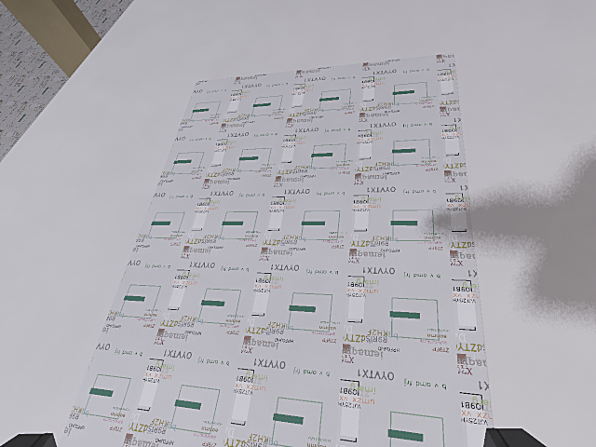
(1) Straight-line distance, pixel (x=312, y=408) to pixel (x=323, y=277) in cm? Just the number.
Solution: 6.6
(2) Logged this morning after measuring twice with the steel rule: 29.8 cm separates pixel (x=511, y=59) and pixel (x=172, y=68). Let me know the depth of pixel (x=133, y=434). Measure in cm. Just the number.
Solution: 20.3
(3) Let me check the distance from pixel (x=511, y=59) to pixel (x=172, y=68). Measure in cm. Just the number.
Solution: 29.8
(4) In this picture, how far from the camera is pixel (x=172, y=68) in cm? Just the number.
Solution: 37.2
